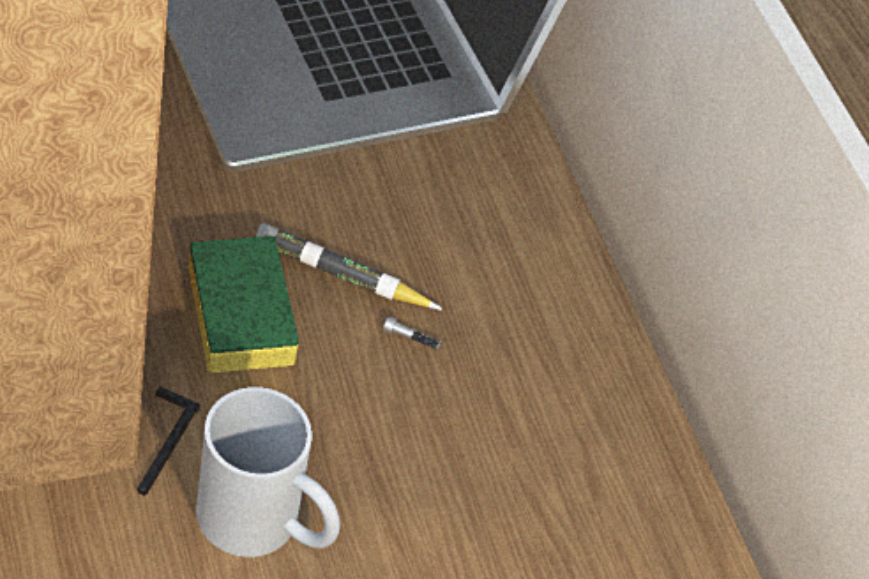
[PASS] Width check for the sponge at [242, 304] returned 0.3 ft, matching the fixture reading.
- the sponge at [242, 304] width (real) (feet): 0.3
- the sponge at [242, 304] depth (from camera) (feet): 6.3
